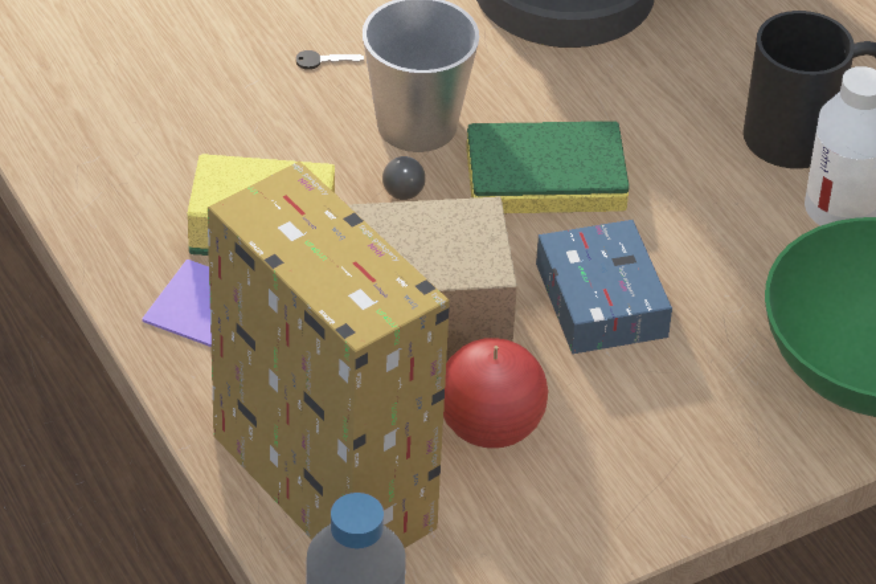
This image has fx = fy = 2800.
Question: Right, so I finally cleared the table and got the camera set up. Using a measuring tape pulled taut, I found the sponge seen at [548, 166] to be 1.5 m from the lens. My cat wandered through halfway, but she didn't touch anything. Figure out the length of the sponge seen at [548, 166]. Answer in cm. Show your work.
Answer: Depth = 150.0 cm (from the question)
Edges: (469, 168), (625, 166)
Span in pixels = √((625 - 469)² + (168 - 166)²) = 156 px
Real span = depth × span in pixels / focal length = 150.0 × 156 / 2800 = 8.4 cm
